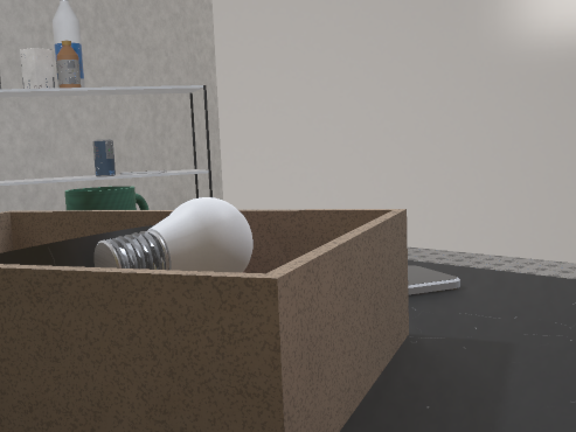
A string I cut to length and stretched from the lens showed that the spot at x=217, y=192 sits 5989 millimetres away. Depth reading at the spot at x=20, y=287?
The depth is 264 millimetres.
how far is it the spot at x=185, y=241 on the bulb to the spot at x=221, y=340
105 millimetres
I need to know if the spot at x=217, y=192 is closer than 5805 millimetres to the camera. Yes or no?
no
